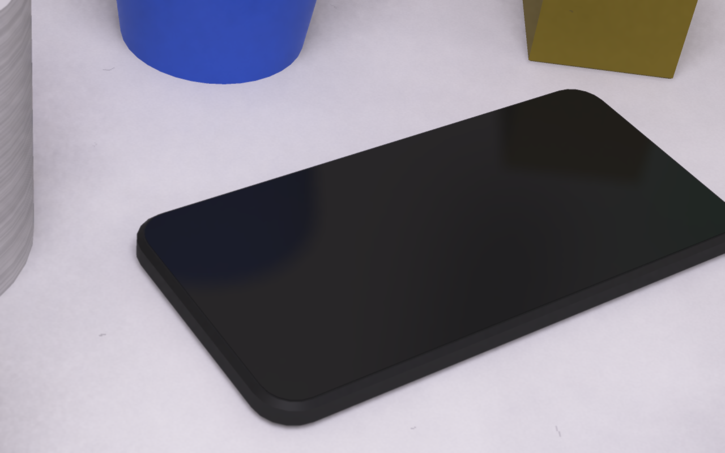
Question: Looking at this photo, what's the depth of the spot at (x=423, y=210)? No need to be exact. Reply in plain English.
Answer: Relative to the camera, the spot at (x=423, y=210) sits at a depth of 16 inches.

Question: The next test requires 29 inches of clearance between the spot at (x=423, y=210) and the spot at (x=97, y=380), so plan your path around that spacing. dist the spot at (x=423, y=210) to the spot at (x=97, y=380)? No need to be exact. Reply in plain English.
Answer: The straight-line distance between the spot at (x=423, y=210) and the spot at (x=97, y=380) is 4 inches.

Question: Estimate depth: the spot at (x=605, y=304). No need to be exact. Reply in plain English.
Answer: The distance from the camera to the spot at (x=605, y=304) is 16 inches.

